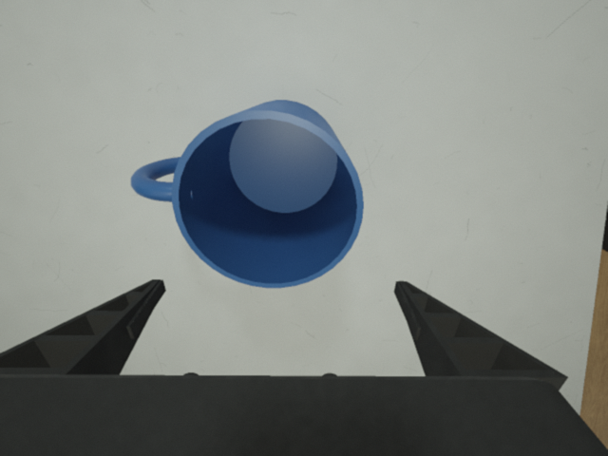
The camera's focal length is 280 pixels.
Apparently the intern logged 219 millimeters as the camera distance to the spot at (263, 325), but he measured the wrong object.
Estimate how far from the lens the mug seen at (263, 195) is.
~218 millimeters

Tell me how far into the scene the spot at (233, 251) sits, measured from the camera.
~157 millimeters

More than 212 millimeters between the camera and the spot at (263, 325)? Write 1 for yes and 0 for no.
1

